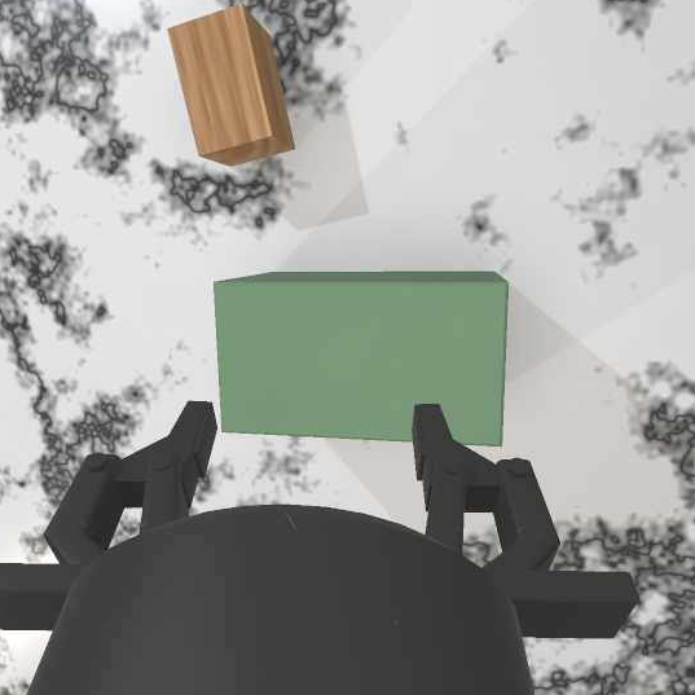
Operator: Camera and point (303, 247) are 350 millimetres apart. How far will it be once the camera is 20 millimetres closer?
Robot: It works out to 330 millimetres.
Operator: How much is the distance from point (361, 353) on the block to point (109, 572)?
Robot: It comes to 165 millimetres.
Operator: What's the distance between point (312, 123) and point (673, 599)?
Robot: 365 millimetres
